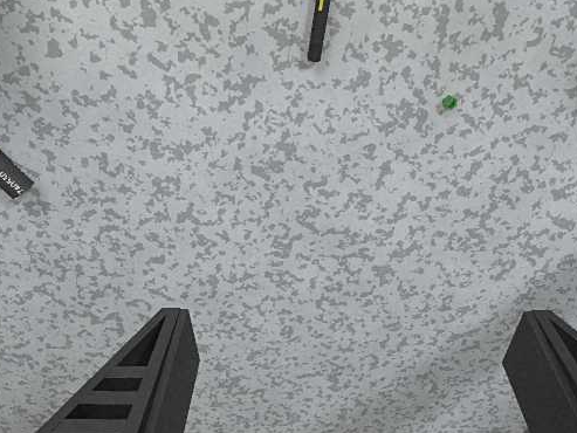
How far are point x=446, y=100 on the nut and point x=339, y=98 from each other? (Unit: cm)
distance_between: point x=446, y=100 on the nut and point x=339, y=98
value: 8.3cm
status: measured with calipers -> 8.3
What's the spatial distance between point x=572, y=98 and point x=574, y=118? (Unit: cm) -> 1.8
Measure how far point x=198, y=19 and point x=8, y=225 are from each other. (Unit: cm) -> 25.8
